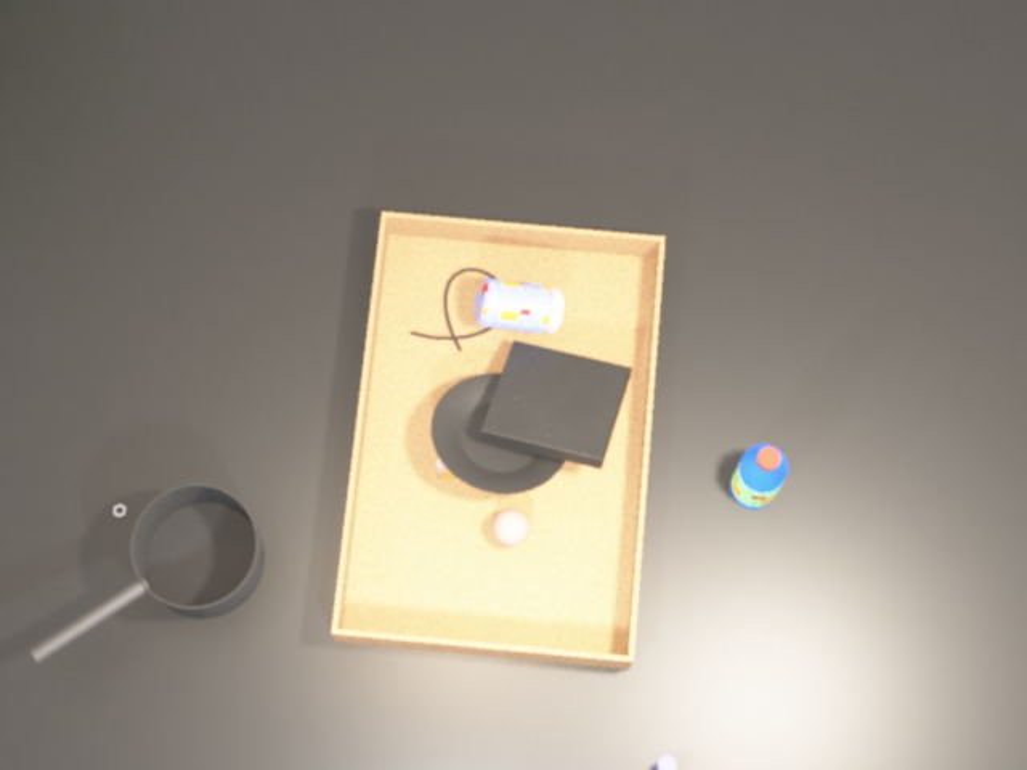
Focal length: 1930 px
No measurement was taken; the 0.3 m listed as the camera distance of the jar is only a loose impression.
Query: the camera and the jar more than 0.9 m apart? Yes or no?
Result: yes
